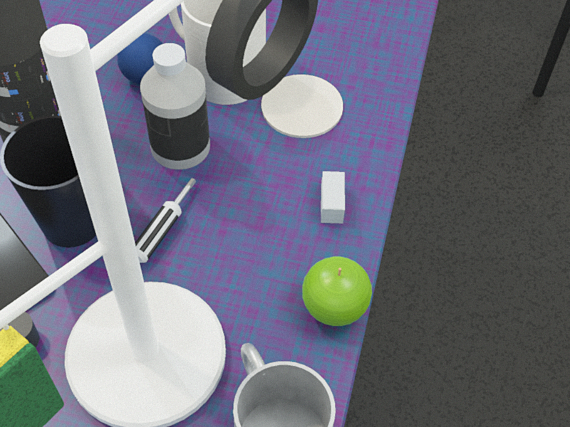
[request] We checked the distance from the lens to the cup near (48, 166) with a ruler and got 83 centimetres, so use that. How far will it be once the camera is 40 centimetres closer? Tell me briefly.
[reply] That comes to 43 centimetres.
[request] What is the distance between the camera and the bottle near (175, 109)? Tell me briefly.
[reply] The distance from the camera to the bottle near (175, 109) is 82.4 centimetres.
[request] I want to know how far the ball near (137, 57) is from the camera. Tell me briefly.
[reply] Along the camera's viewing axis, the ball near (137, 57) is 92.4 centimetres out.
